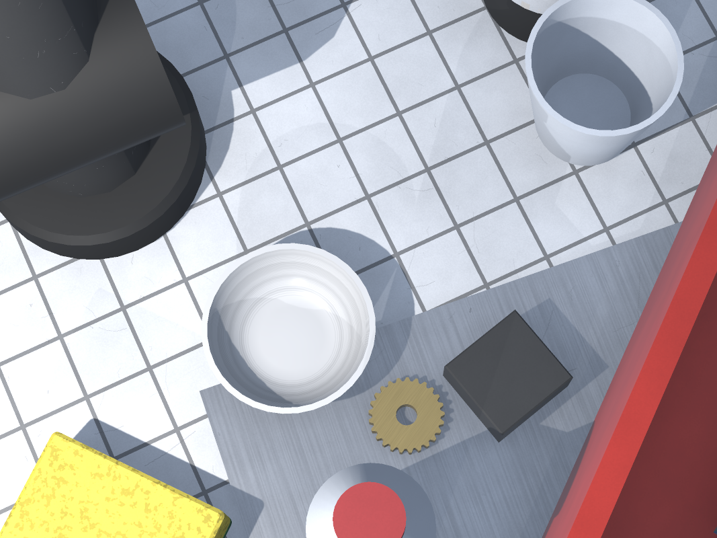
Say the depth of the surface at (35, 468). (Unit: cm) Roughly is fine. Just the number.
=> 73
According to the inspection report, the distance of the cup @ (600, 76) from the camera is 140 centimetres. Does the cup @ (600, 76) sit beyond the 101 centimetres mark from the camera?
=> yes
